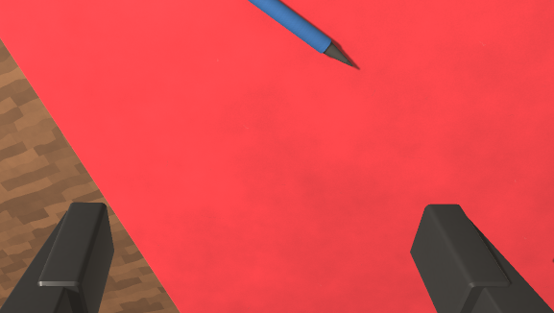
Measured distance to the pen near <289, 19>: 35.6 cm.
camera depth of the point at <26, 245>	198 cm.
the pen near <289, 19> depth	35.6 cm.
